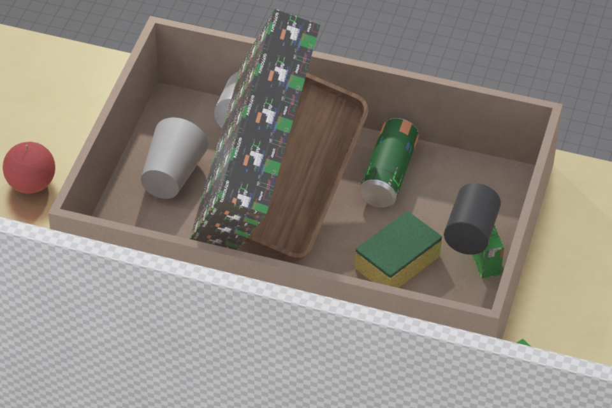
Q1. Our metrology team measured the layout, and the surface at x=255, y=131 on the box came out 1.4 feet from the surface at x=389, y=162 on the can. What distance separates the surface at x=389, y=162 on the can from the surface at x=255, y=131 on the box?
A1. Straight line: 1.4 feet.

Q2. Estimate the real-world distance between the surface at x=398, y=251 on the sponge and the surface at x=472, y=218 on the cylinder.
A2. Straight line: 0.5 feet.

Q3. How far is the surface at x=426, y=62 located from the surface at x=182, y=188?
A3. It comes to 5.9 feet.

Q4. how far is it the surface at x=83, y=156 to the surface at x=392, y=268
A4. Straight line: 1.8 feet.

